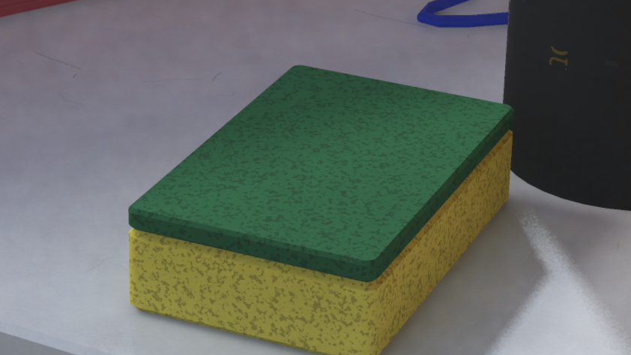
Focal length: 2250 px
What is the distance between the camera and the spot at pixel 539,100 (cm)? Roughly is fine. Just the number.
65
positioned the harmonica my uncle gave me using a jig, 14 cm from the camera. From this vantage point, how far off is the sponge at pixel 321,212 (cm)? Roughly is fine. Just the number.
58
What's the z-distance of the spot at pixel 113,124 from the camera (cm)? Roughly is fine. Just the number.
70
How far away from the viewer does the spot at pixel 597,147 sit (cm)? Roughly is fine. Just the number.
64
